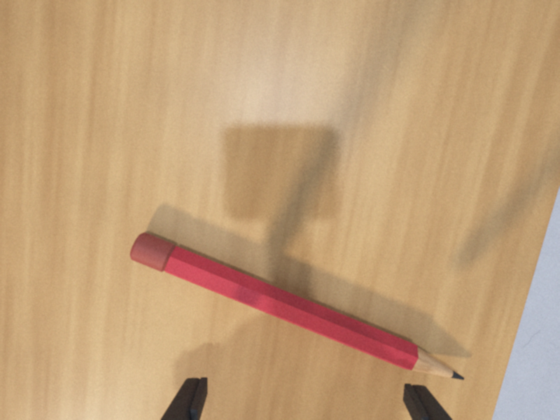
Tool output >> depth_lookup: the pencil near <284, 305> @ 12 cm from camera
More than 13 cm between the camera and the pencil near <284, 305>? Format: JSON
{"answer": false}
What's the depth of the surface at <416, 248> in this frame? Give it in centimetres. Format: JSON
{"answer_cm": 13}
